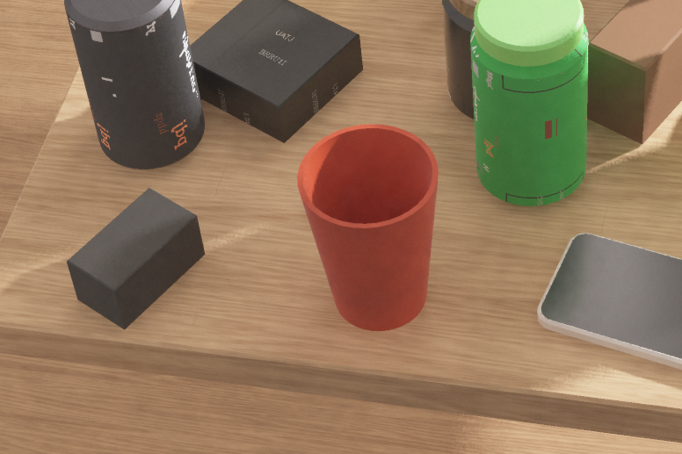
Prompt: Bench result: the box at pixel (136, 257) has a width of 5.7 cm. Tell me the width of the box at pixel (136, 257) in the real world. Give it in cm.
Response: 5.7 cm.

